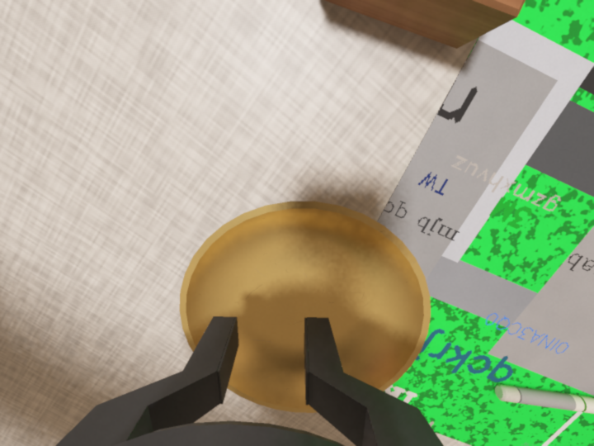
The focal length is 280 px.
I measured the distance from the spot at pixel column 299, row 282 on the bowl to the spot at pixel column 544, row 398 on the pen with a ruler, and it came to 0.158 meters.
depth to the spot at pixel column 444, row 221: 0.14 meters
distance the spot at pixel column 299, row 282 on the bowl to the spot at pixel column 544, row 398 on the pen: 0.158 meters
